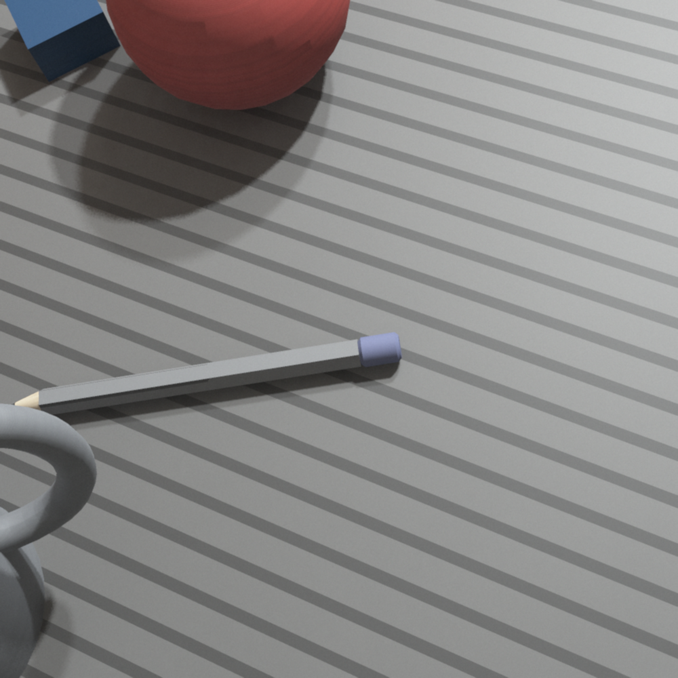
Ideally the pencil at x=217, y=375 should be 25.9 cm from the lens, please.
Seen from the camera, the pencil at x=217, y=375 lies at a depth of 32.4 cm.
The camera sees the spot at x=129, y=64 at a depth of 38.4 cm.
